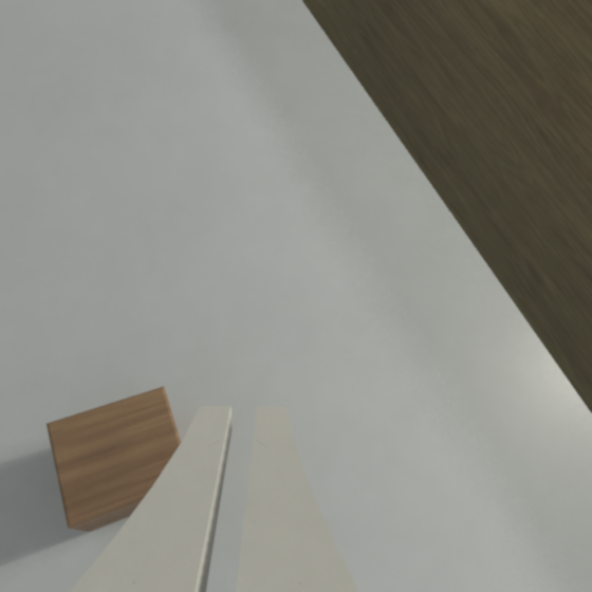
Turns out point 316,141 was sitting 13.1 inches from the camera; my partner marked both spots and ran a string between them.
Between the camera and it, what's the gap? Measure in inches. 13.1 inches
